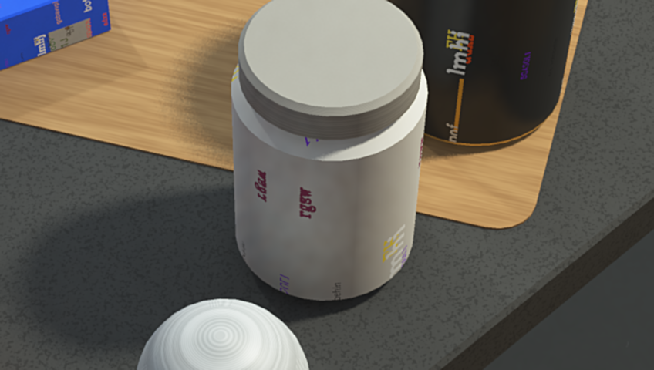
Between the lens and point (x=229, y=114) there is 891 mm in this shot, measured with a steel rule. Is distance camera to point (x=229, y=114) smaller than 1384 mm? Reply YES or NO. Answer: YES
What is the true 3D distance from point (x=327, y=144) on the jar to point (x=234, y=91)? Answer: 55 mm
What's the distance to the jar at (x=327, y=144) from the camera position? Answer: 721 mm
